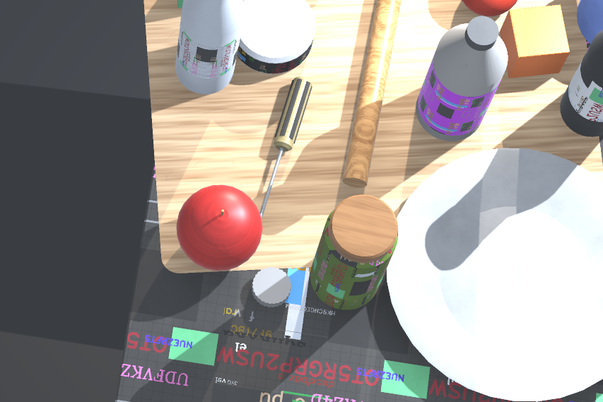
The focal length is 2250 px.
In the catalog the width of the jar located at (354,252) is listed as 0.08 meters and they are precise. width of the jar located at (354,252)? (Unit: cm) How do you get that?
Physical size = 8.0 cm (given)
So the width is 8.0 cm.
